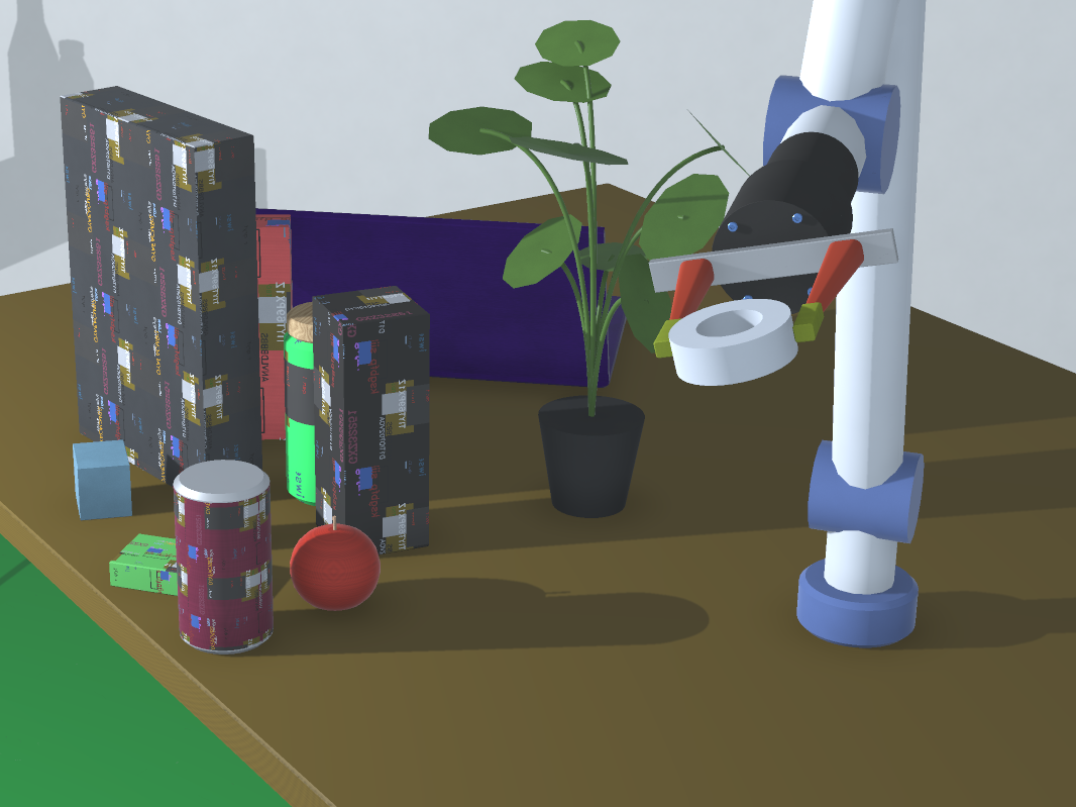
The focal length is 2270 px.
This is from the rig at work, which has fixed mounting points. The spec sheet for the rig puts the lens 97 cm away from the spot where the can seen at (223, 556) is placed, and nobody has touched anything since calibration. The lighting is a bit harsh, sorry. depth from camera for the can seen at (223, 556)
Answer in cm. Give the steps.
Distance = 97.0 cm (your figure)
So the depth is 97.0 cm.
